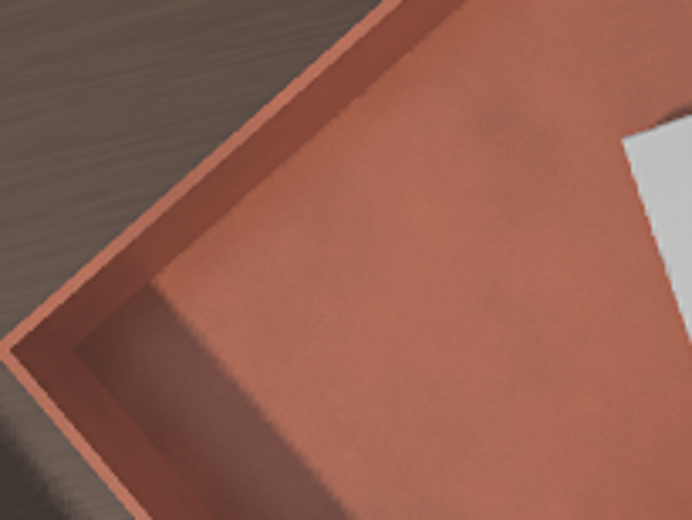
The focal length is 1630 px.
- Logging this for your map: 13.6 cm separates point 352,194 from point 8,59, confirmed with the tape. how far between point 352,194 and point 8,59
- 13.6 cm
